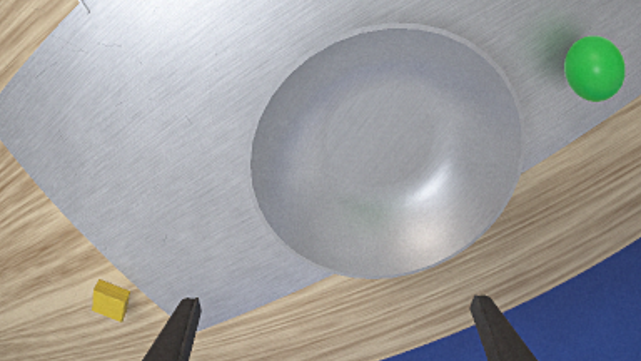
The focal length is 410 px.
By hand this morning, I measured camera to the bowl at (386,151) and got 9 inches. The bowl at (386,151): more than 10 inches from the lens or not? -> No.
